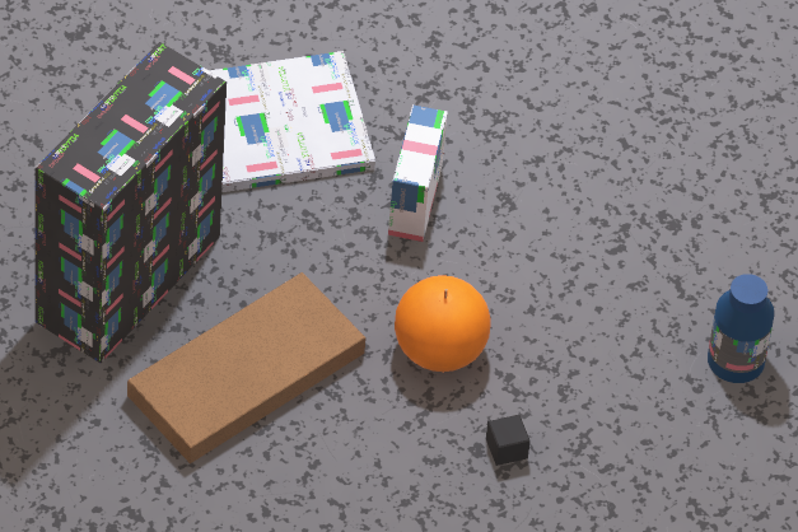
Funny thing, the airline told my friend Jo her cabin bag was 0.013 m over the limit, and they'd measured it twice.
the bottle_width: 0.05 m
